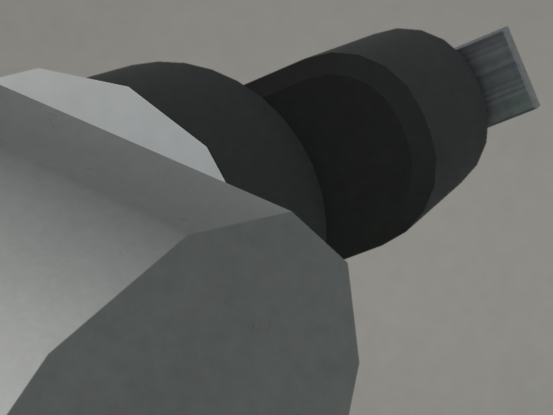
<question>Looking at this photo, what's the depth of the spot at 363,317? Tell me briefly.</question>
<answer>In camera coordinates, the spot at 363,317 has a depth of 222.5 cm.</answer>
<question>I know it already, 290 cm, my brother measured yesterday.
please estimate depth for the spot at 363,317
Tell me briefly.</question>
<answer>The spot at 363,317 is at a depth of 290 cm.</answer>
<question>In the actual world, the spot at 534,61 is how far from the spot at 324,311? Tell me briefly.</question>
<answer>Taking depth into account, the spot at 534,61 and the spot at 324,311 are 343.4 cm apart.</answer>
